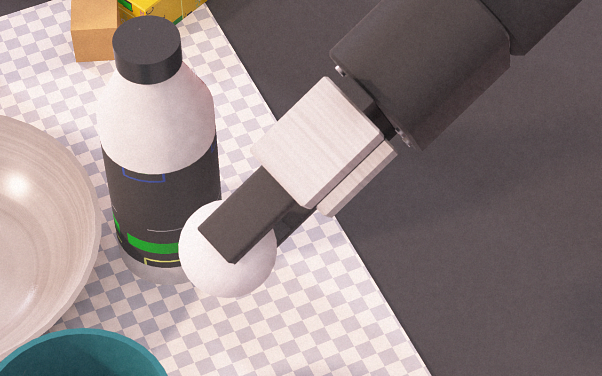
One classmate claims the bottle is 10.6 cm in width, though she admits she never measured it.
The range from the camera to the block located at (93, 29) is 83.6 cm.
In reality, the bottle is 5.3 cm wide.
